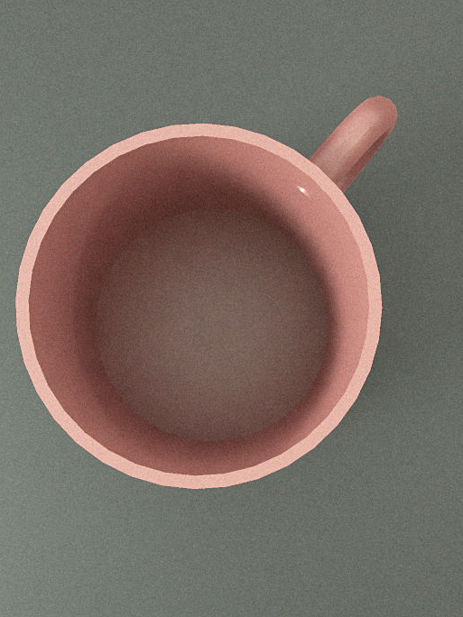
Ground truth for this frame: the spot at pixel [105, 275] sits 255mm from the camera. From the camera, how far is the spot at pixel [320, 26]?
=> 265mm.
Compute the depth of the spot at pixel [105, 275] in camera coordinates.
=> 255mm.
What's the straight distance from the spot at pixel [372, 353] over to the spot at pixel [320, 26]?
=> 121mm.
